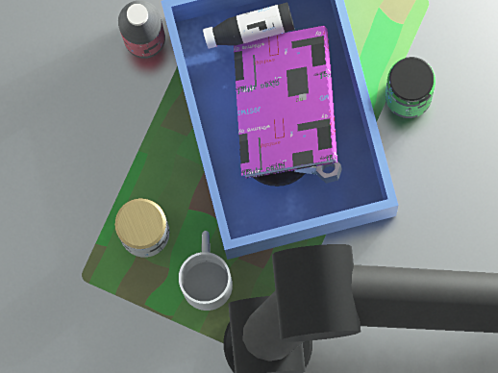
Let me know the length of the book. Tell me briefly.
About 0.21 metres, I think.
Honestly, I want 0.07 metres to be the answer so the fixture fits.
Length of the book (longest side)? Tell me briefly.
Roughly 0.21 metres.
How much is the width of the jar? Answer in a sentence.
I'd put it at 0.07 metres.
